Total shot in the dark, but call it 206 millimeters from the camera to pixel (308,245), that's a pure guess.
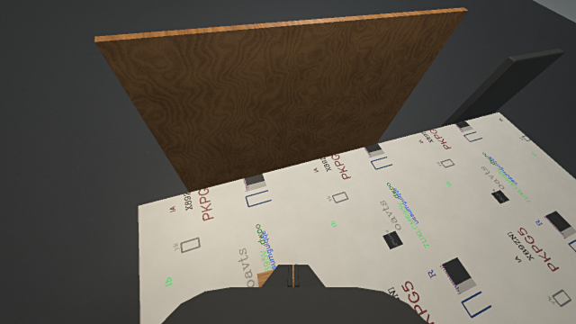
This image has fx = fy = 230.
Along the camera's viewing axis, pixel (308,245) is 420 millimeters out.
